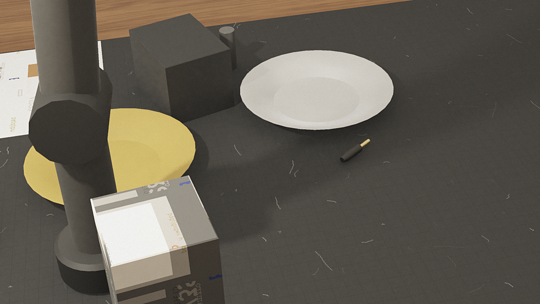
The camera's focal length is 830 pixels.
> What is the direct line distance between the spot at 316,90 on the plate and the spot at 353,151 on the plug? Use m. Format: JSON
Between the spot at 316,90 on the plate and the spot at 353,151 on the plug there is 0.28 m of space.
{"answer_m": 0.28}
